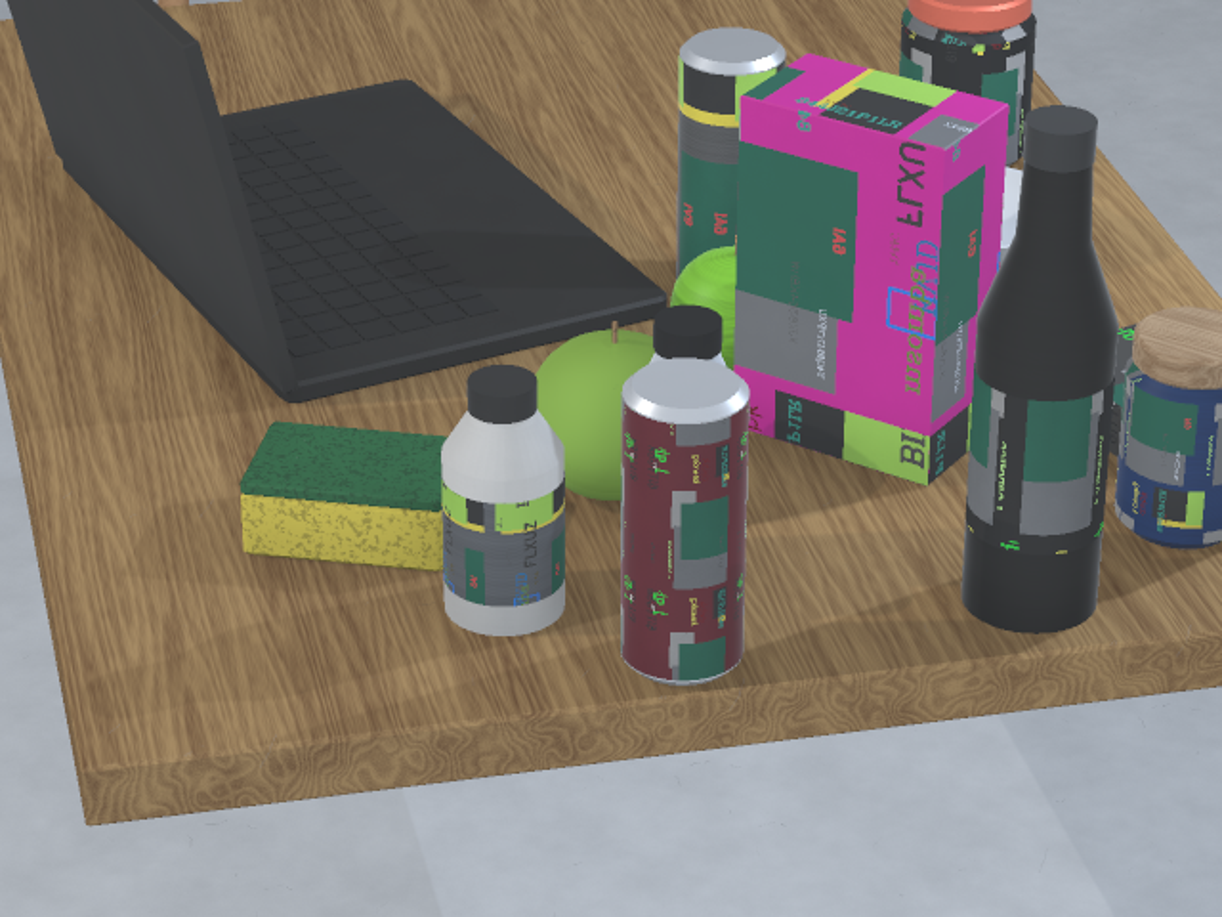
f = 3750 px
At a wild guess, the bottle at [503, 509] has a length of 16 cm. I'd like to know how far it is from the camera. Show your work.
Physical span ≈ 11.9 cm
Endpoints: (503, 365), (503, 635)
Span in pixels = 635 - 365 = 270 px
Depth = focal length * physical span / span in pixels = 3750 * 11.9 / 270 = 165.3 cm
